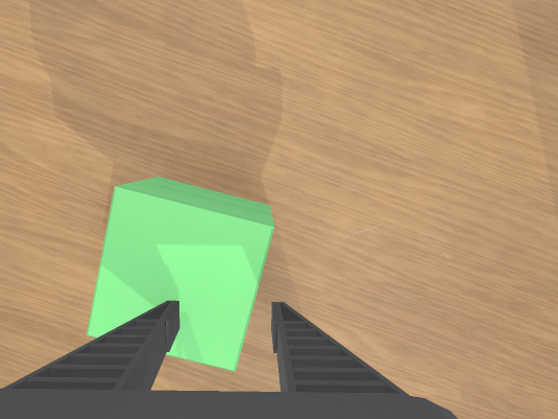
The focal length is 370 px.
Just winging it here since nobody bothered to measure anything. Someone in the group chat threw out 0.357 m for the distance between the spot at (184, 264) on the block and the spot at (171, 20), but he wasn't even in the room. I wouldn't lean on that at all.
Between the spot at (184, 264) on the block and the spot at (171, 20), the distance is 0.116 m.
